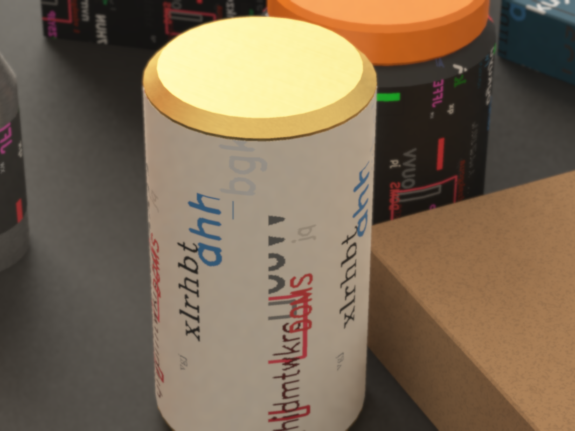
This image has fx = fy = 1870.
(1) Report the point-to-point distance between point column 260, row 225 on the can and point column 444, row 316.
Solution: 0.079 m
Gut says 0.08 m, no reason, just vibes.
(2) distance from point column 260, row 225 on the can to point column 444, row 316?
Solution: 0.079 m
